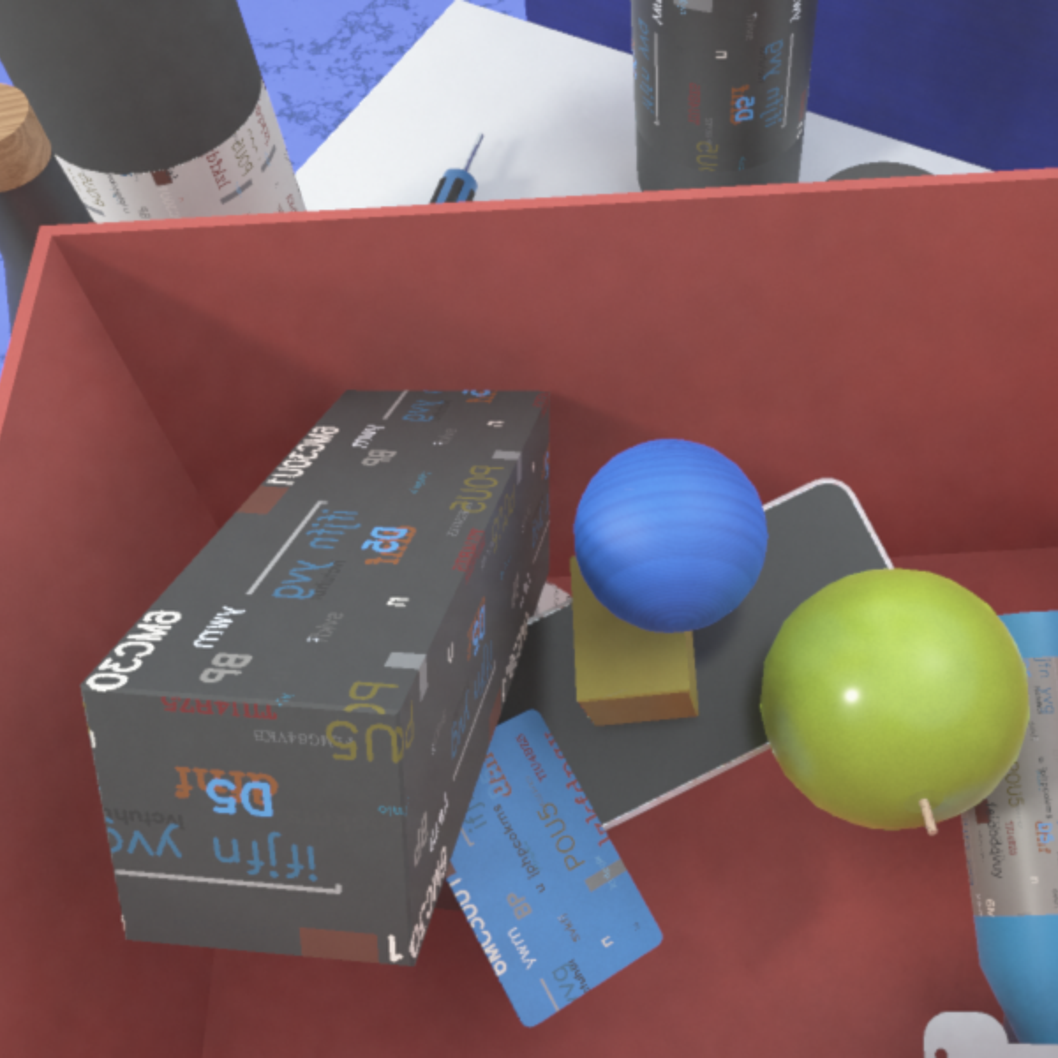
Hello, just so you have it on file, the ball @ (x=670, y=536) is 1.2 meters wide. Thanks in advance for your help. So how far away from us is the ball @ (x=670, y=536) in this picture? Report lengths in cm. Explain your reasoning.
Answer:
1.2 meters can't be right, so I'll go by the picture.
True size: about 5.4 cm
Endpoints: (575, 536), (766, 536)
Size in the image = 766 - 575 = 191 px
Focal length: about 1290 px
Distance = focal length * true size / size in the image = 1290 * 5.4 / 191 = 36.5 cm
